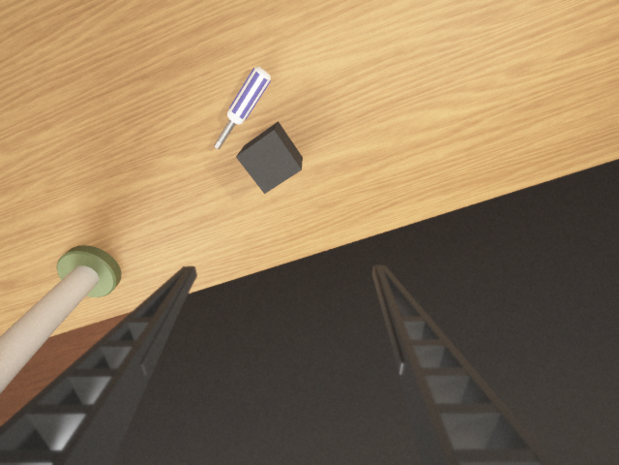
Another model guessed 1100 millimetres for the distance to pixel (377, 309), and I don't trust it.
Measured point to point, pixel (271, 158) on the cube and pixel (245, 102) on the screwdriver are 75 millimetres apart.
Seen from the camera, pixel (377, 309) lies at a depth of 844 millimetres.
